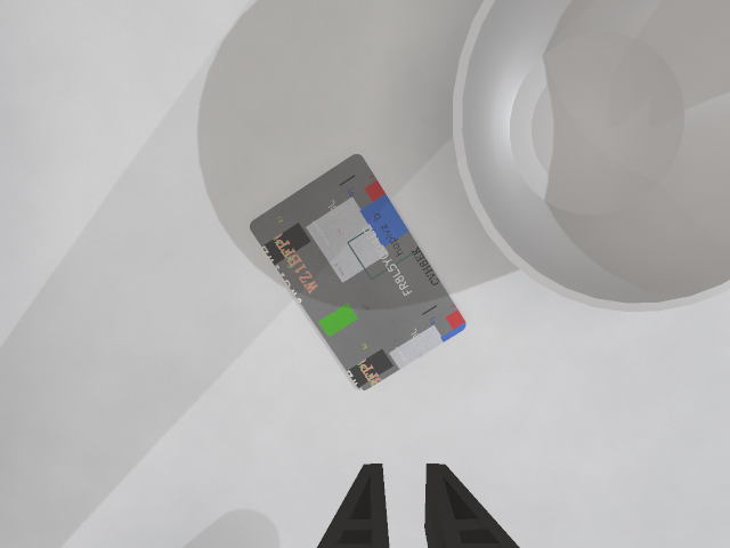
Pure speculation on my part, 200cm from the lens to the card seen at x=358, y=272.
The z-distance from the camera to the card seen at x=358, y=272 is 20.9cm.
